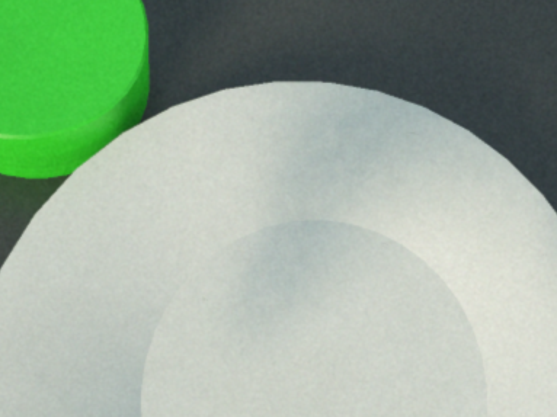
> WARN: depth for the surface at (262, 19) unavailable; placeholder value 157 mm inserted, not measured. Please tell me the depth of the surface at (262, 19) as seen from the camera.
196 mm
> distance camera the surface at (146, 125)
165 mm
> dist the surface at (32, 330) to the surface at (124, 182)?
38 mm
